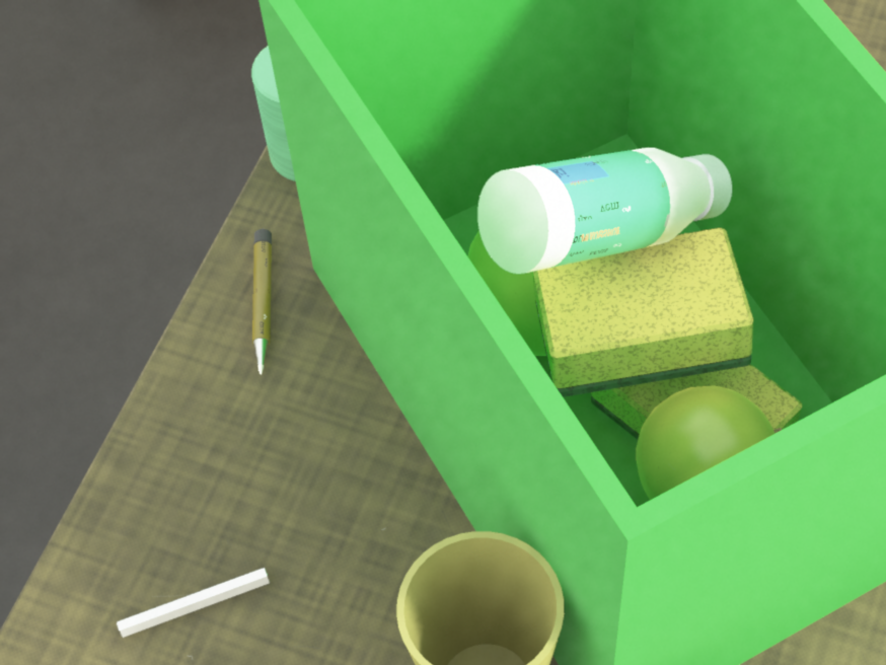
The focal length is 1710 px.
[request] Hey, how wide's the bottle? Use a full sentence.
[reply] The width across the bottle works out to 4.3 cm.
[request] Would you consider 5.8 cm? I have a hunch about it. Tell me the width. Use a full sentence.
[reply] The width of the bottle is 4.3 cm.
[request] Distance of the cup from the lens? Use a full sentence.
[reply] The camera sees the cup at a depth of 79.3 cm.
